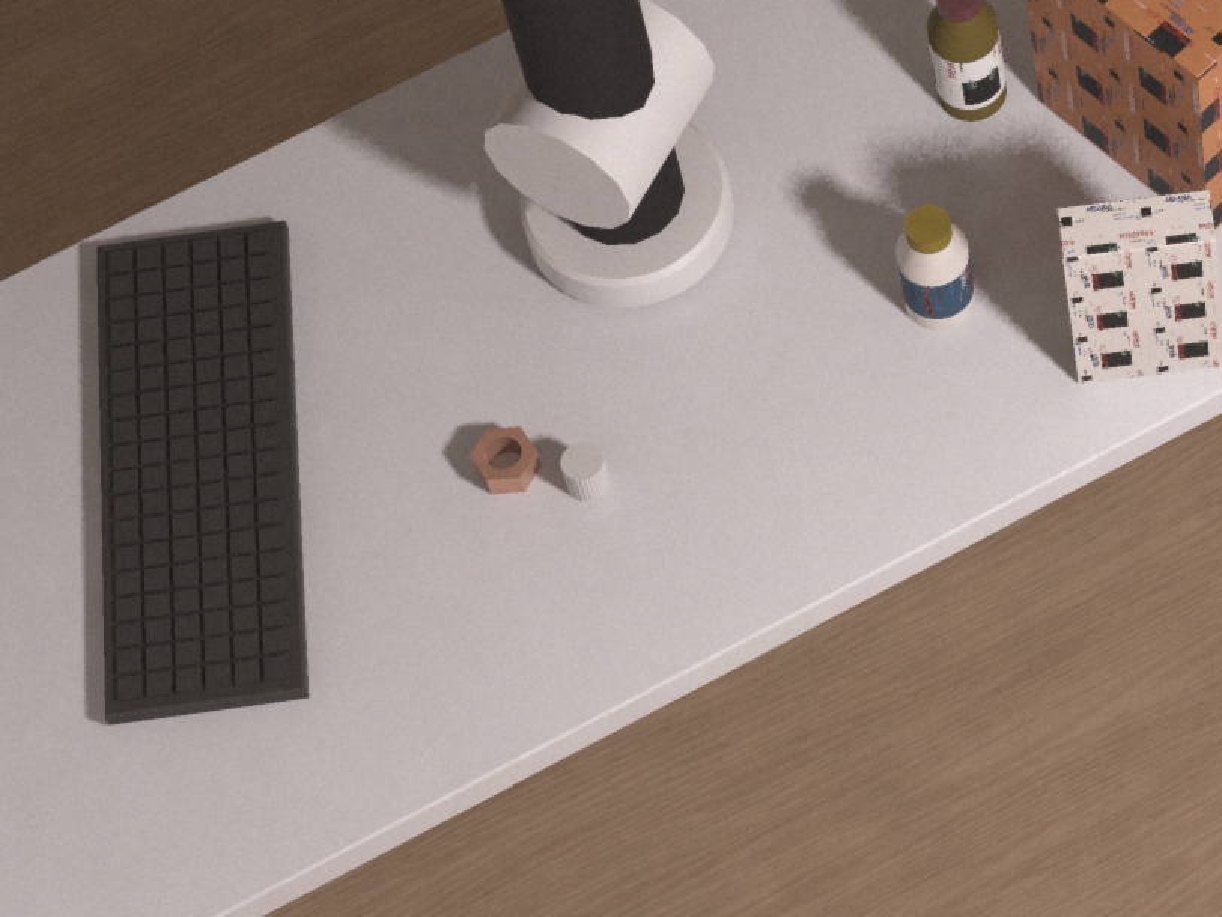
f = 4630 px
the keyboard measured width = 0.13 meters
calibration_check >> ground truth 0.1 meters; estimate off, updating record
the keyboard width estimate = 0.1 meters
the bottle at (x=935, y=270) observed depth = 2.3 meters
